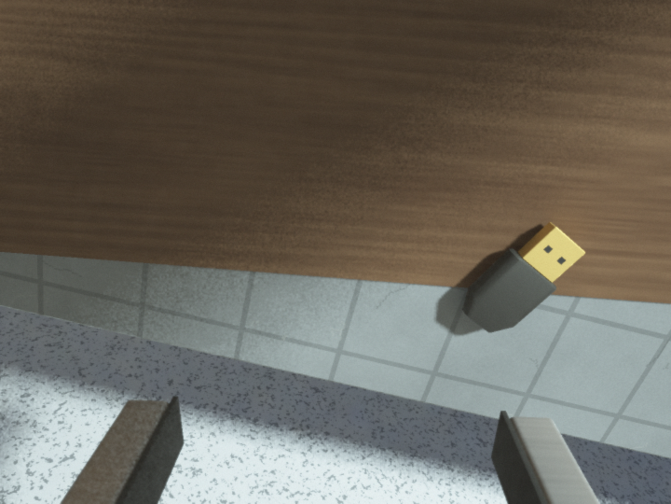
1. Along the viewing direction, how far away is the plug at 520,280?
The range from the camera to the plug at 520,280 is 12.7 centimeters.
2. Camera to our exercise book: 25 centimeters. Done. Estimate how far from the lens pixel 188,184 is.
Seen from the camera, pixel 188,184 lies at a depth of 12.8 centimeters.
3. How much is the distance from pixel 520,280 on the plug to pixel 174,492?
The straight-line distance between pixel 520,280 on the plug and pixel 174,492 is 36 centimeters.
